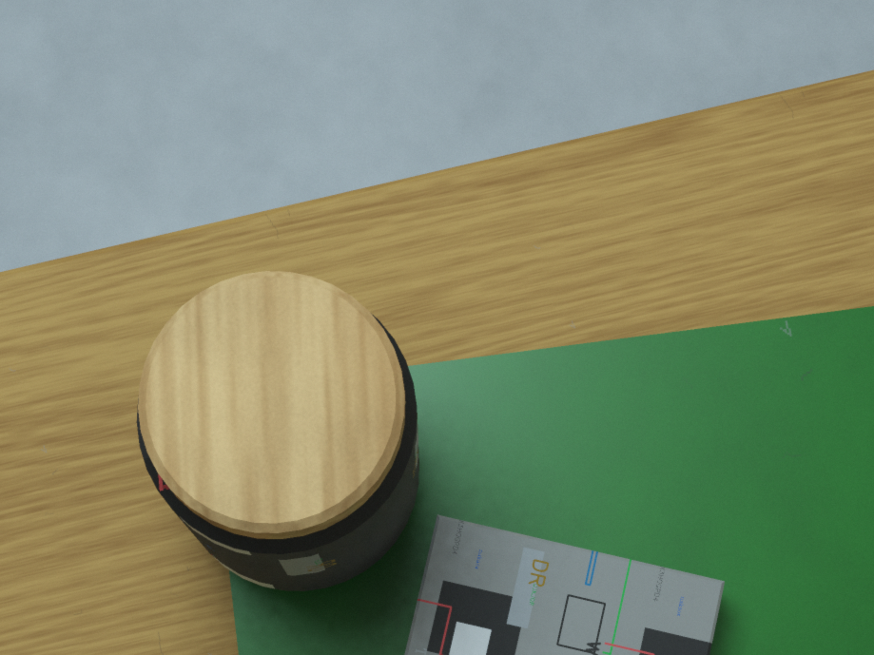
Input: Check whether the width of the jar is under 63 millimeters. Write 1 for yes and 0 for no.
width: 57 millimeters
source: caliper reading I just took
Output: 1
